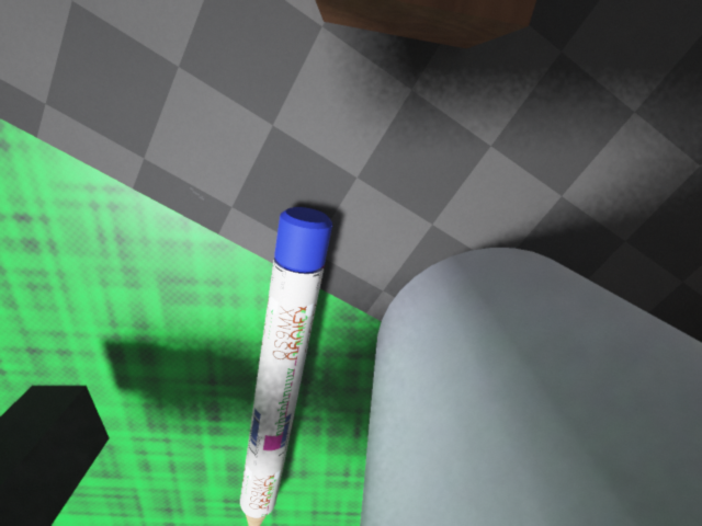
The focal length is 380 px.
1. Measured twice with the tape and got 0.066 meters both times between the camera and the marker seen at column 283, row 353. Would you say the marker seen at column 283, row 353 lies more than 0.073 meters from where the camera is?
no
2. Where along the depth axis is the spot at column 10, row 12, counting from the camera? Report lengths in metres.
0.052
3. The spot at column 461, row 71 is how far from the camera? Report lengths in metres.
0.055
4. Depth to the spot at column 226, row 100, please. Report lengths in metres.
0.057
